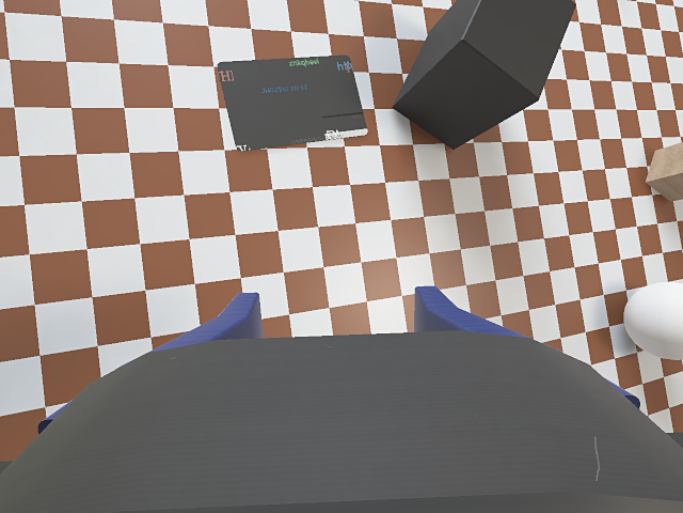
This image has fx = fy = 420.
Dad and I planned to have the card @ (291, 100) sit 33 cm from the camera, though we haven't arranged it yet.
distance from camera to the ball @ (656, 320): 29 cm
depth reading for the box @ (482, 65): 22 cm
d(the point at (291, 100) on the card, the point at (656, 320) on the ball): 29 cm
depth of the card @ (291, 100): 26 cm
